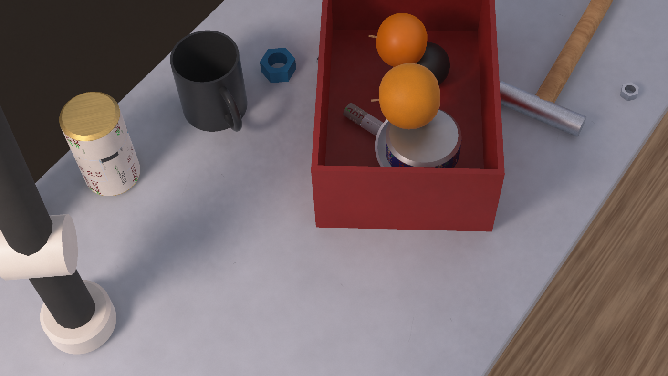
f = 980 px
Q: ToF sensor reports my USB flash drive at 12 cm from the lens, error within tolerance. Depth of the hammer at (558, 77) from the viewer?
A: ~119 cm
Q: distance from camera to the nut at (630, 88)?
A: ~121 cm
